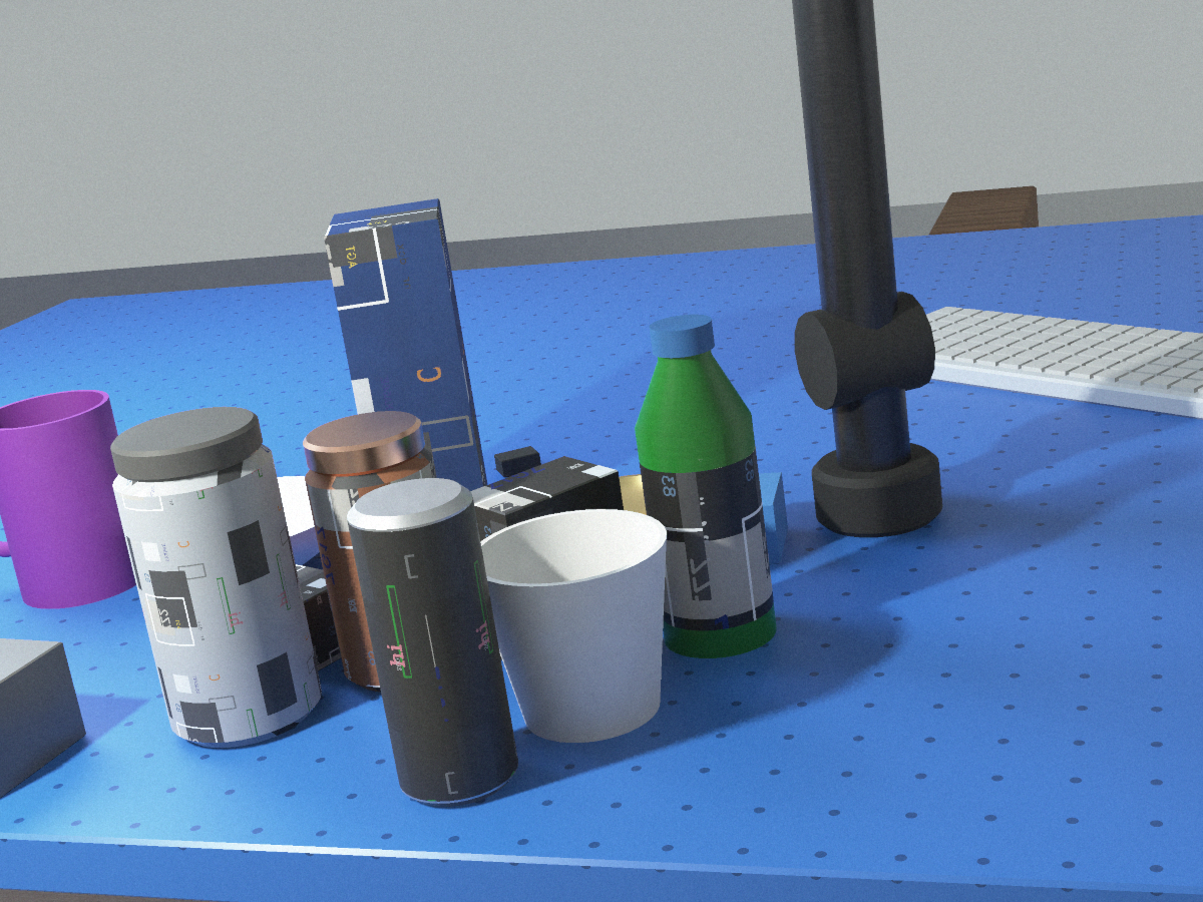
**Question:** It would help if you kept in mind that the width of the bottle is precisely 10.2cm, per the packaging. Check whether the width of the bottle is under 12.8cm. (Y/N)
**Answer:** Y

